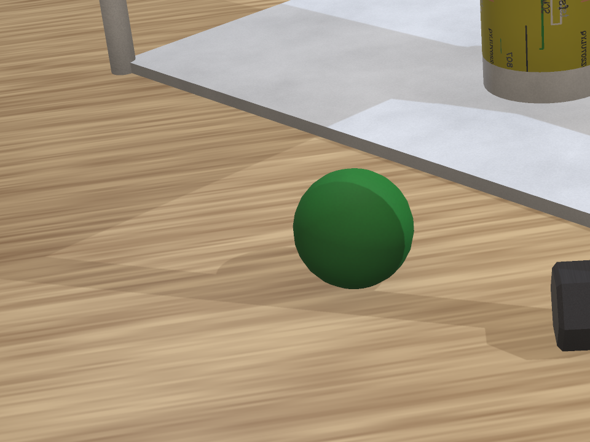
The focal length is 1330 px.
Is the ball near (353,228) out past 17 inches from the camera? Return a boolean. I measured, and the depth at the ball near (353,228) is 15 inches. false
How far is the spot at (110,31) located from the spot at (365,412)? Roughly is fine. 12 inches
